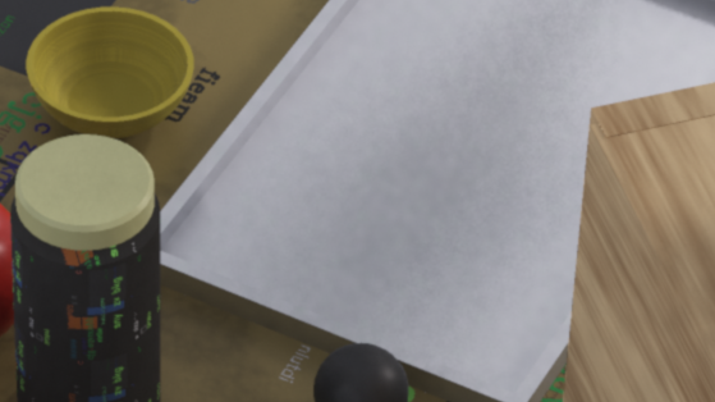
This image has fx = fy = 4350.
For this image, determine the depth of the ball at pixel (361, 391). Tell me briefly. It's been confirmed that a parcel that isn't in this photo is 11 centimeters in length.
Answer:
Maybe 192 centimeters.
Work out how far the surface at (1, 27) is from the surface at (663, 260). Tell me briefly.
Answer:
Estimated: 58 centimeters.
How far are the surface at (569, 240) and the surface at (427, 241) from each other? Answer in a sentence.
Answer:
It's about 7 centimeters.
